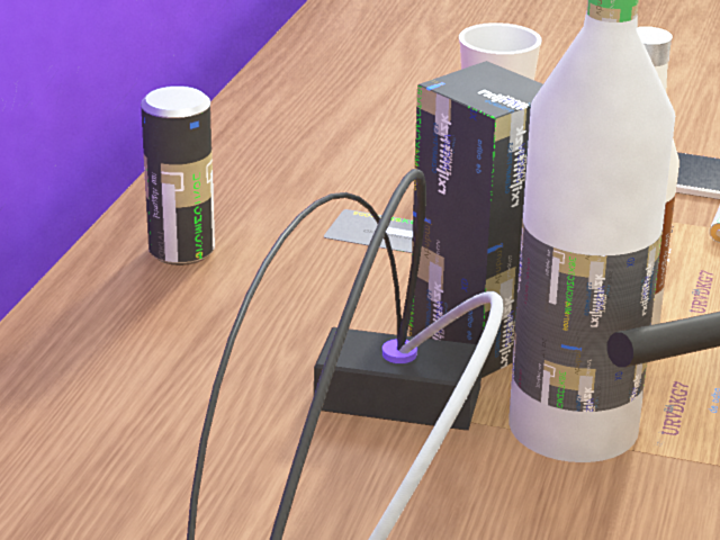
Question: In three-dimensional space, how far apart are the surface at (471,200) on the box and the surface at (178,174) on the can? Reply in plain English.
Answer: From the surface at (471,200) on the box to the surface at (178,174) on the can it is 26.5 cm.

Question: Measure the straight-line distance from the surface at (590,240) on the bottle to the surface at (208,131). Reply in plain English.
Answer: Between the surface at (590,240) on the bottle and the surface at (208,131), the distance is 37.9 cm.

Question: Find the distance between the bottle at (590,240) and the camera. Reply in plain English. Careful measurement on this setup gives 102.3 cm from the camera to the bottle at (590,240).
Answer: Measured from the camera, the bottle at (590,240) is 102.3 cm away.

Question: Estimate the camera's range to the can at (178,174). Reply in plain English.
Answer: The camera is separated from the can at (178,174) by 128.6 cm.

